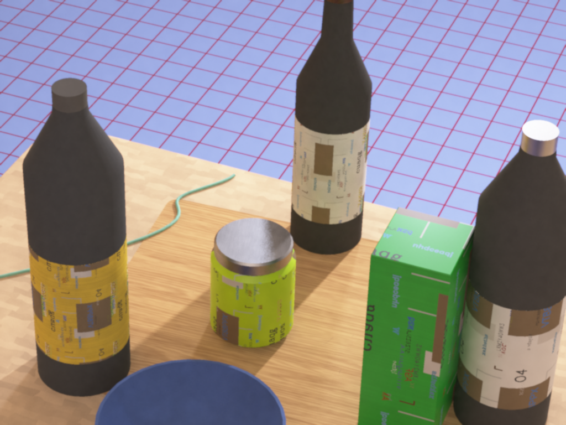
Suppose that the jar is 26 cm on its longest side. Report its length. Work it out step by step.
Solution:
Real size = 26.0 cm (given)
There's nothing to calculate: the length is 26.0 cm.
